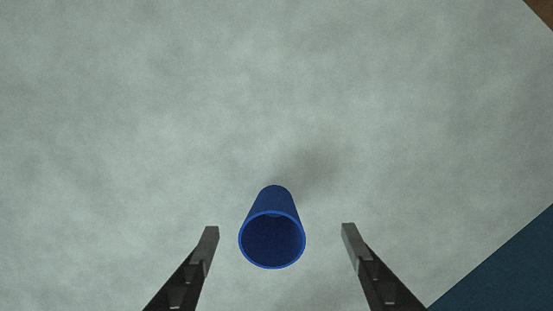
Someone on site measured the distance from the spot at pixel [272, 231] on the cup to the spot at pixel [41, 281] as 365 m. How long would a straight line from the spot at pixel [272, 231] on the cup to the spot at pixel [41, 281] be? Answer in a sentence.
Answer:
It looks closer to 365 mm, so I'd double-check that 365 m.
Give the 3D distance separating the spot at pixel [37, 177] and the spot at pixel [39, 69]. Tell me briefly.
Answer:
About 139 mm.
